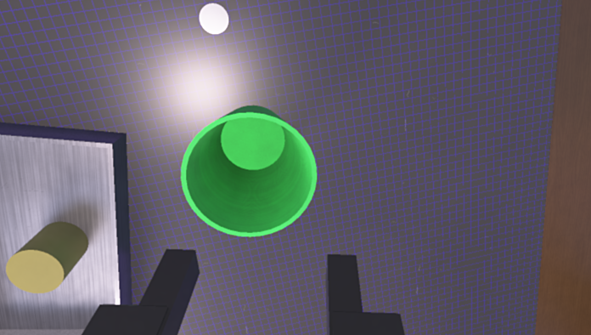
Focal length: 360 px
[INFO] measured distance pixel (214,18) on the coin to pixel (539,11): 29 centimetres
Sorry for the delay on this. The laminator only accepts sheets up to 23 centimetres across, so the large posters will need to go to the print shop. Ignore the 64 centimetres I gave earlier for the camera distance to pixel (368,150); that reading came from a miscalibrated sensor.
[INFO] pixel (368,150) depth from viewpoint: 34 centimetres
